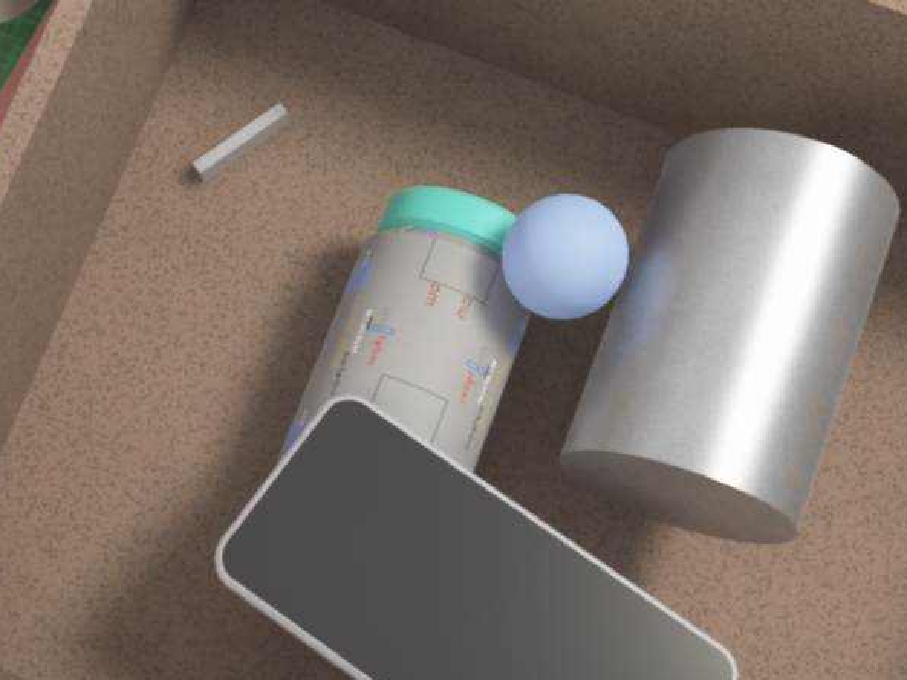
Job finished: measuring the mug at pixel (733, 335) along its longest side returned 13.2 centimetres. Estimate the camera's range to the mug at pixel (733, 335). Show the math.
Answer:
Physical span ≈ 13.2 cm (given)
Opposite edges: (669, 524), (798, 136)
Span in pixels = √((798 − 669)² + (524 − 136)²) = 409 px
Focal length ≈ 1360 px
Distance = focal length × physical span ÷ span in pixels = 1360 × 13.2 ÷ 409 = 43.9 cm
